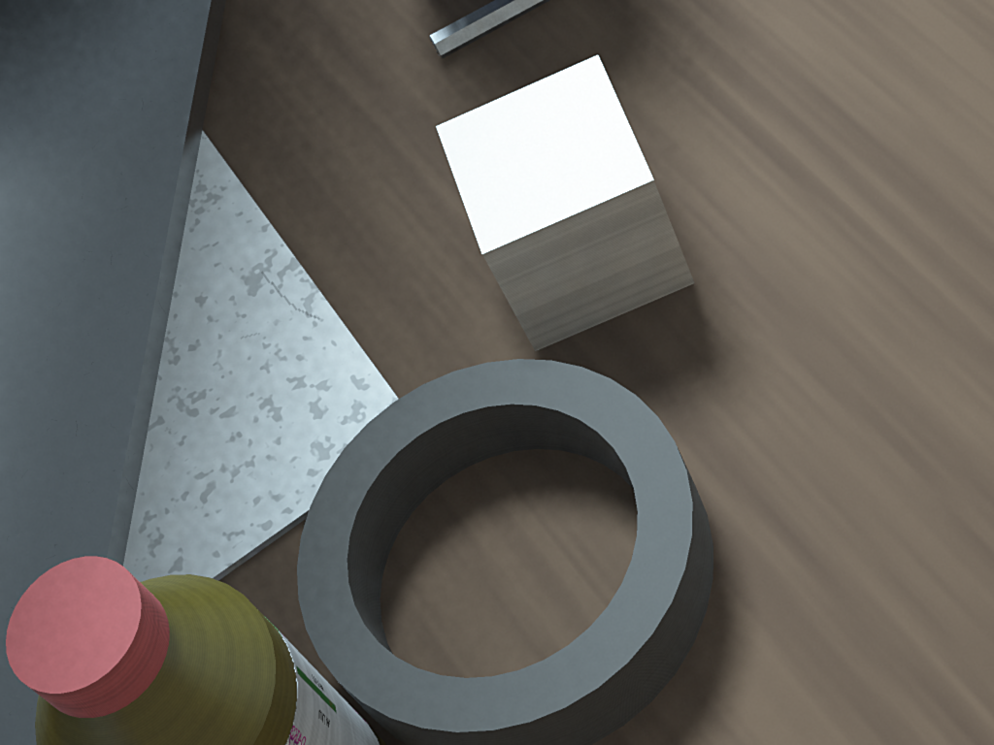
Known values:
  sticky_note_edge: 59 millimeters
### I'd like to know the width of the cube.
48 millimeters

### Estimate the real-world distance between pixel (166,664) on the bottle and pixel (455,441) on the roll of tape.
139 millimeters

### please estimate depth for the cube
503 millimeters

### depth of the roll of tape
517 millimeters

